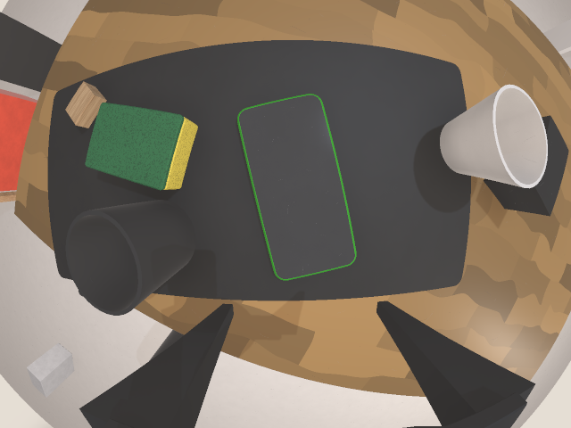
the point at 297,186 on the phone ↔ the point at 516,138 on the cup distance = 22.2 cm
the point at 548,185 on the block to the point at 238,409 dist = 171 cm
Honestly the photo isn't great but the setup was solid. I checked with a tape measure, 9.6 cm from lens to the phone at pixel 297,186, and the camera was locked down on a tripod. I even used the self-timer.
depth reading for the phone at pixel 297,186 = 9.6 cm
